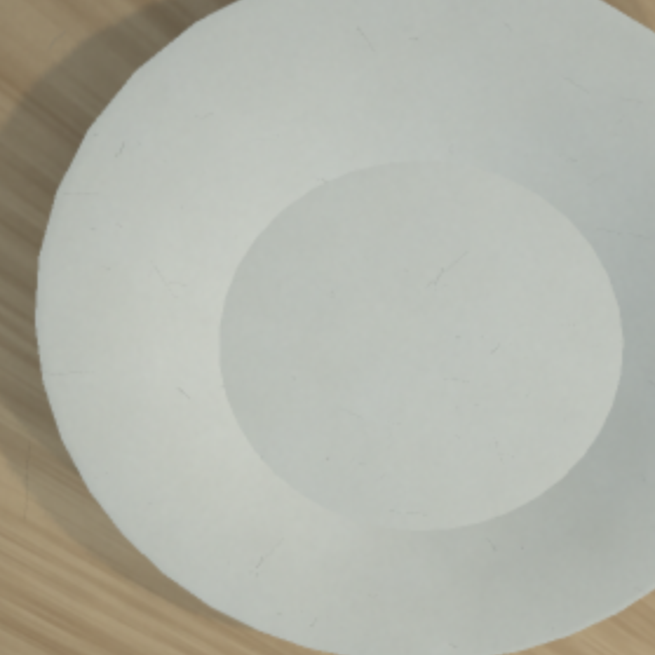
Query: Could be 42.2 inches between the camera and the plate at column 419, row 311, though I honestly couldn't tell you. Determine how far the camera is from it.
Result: 8.7 inches
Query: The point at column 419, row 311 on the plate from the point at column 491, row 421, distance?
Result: 1.7 inches
